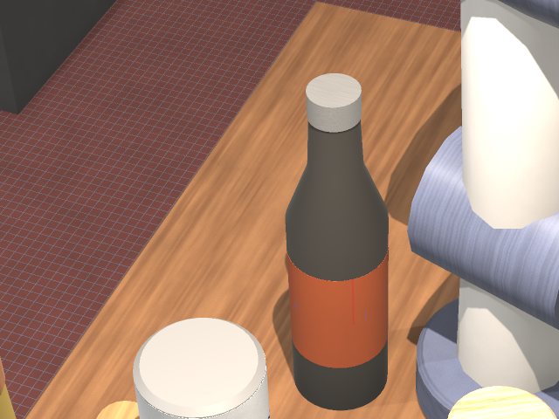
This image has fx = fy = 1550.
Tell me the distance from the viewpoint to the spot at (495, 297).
88 cm.
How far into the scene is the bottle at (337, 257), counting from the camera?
I'd estimate 88 cm.
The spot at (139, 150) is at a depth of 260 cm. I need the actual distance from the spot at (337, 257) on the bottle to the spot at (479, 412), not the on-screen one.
14 cm
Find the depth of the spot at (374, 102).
The camera is 119 cm from the spot at (374, 102).
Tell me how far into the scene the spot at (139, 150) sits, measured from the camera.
No need to estimate: it's 260 cm.
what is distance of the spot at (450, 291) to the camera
The camera is 104 cm from the spot at (450, 291).
